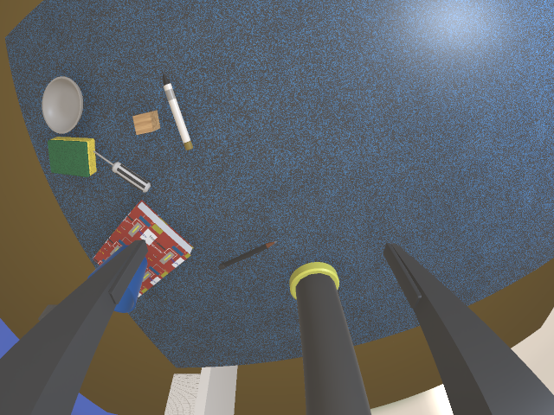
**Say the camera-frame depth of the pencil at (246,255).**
422 millimetres

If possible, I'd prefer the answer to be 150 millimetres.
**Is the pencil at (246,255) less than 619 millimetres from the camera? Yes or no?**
Yes

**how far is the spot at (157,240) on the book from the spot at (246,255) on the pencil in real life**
147 millimetres

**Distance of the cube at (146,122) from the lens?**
301 millimetres

